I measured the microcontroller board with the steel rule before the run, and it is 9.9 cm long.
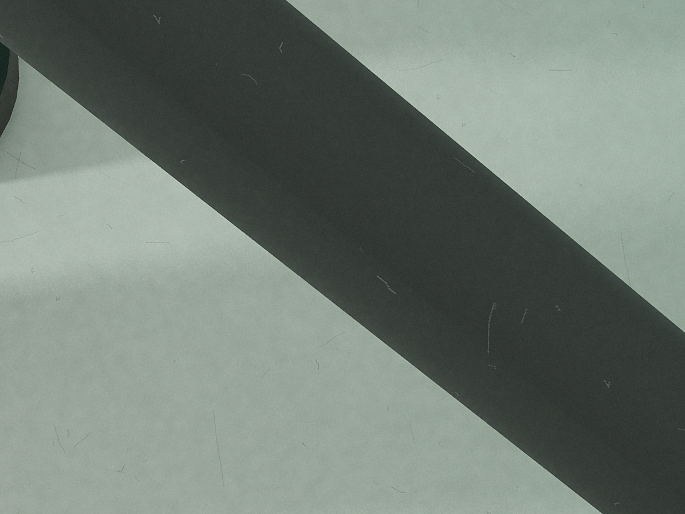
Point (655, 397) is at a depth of 64.8 cm.
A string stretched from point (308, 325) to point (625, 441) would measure 25.1 cm.
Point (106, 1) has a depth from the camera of 58.5 cm.
